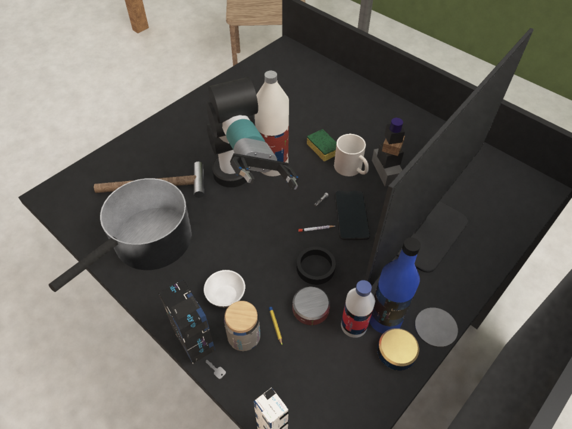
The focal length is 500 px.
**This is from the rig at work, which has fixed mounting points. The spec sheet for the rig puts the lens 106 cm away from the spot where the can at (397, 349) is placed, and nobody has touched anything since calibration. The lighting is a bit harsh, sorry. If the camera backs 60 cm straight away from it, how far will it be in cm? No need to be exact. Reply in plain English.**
That would be 166 cm.

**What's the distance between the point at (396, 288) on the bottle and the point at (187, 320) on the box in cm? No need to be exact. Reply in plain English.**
I get 41 cm.

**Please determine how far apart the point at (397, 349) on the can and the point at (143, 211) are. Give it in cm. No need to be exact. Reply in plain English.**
Straight line: 73 cm.

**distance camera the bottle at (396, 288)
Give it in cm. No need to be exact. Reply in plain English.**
It's 97 cm away.

